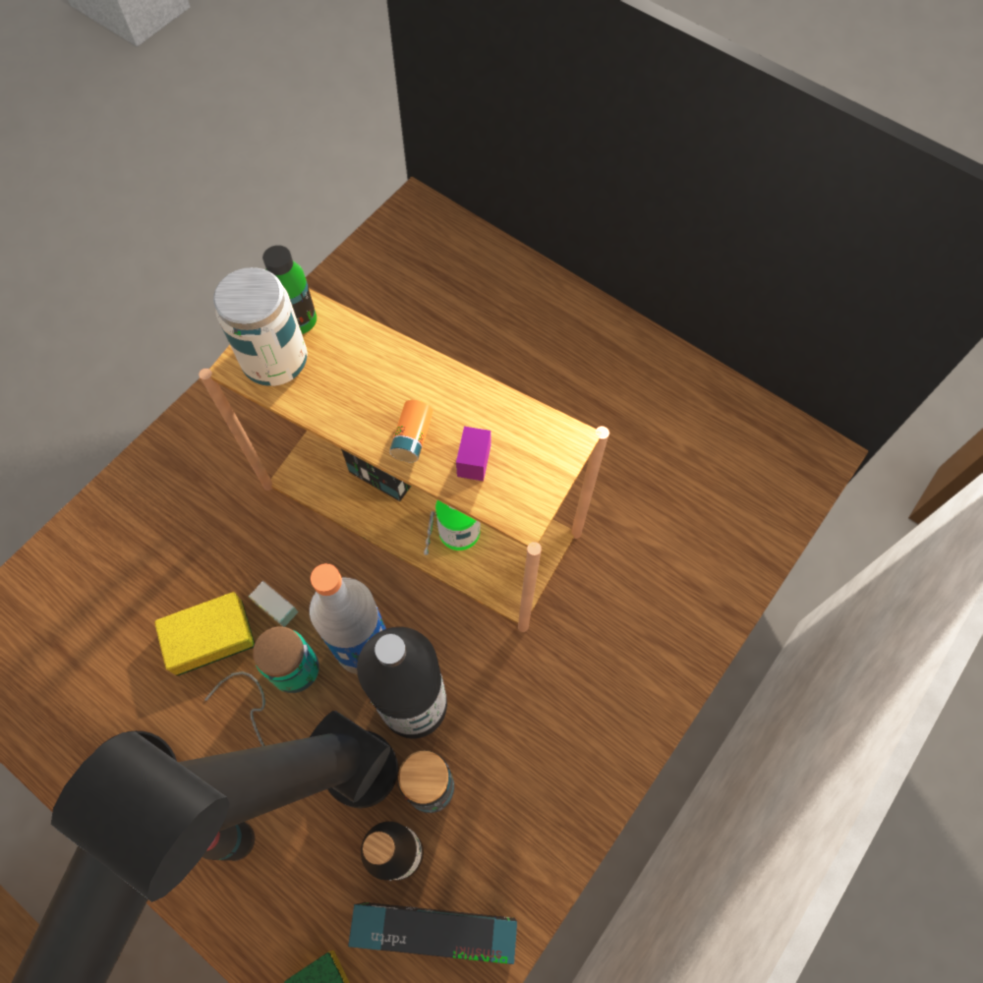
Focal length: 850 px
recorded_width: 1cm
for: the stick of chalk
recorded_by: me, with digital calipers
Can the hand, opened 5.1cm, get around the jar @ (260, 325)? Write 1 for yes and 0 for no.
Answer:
0
